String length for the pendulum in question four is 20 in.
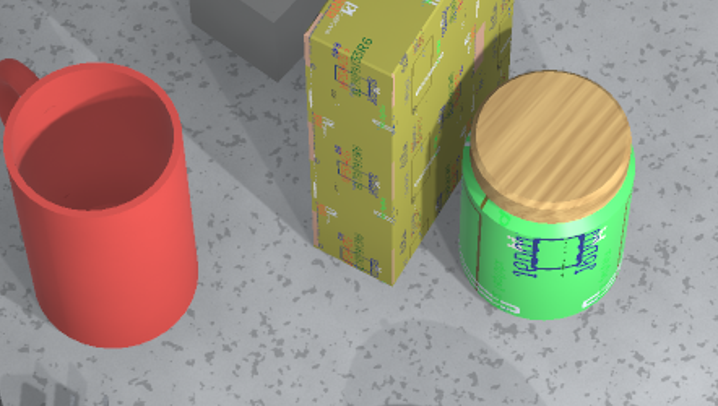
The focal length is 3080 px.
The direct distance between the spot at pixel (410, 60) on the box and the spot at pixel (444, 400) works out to 6.7 in.
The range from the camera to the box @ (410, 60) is 43.2 in.
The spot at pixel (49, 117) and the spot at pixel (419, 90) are 5.8 in apart.
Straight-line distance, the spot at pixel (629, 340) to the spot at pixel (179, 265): 7.1 in.
